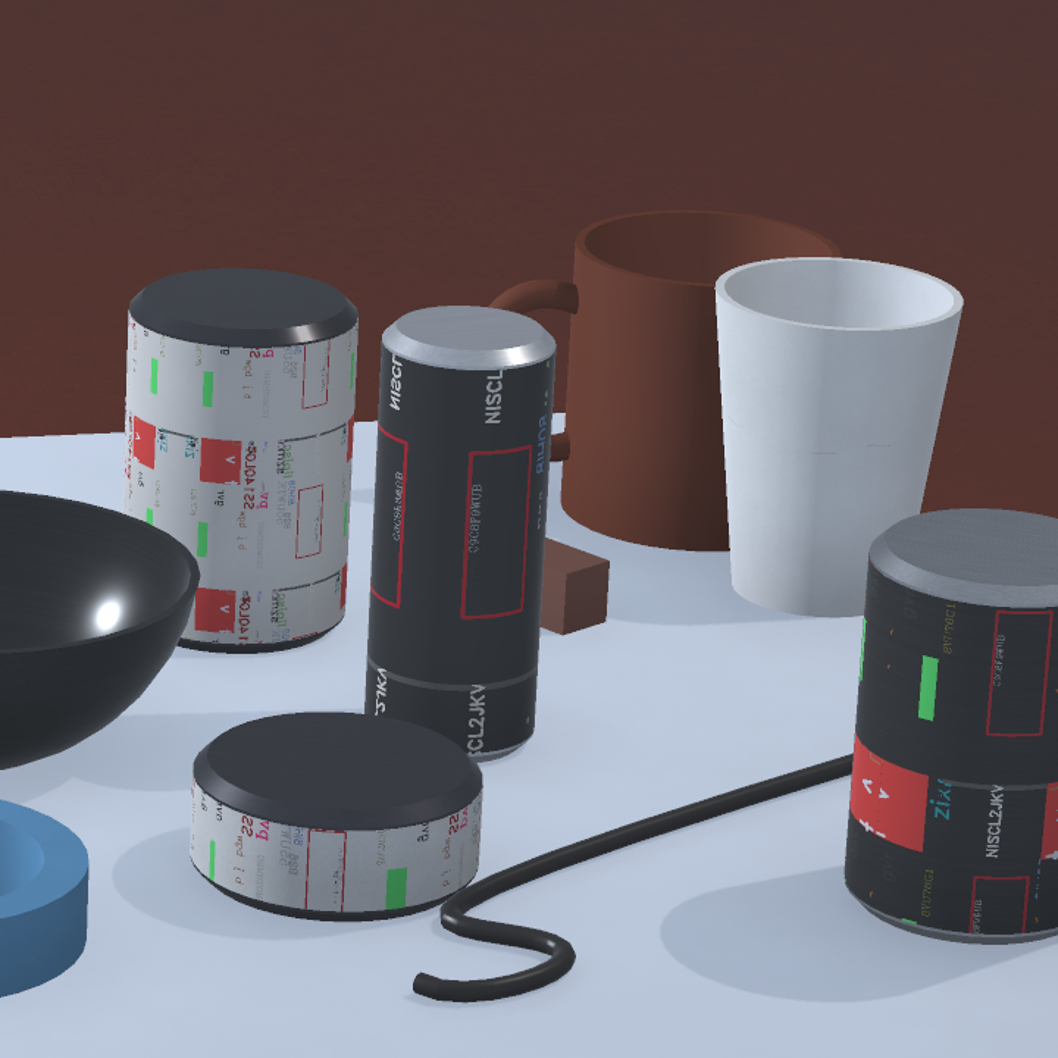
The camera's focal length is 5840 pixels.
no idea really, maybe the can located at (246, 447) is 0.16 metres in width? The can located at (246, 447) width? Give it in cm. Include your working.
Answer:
Distance ≈ 188.2 cm
Opposite edges: (124, 457), (351, 464)
Apparent size = sqrt((351 - 124)^2 + (464 - 457)^2) = 227 px
Real size = distance * apparent size / focal length = 188.2 * 227 / 5840 = 7.3 cm
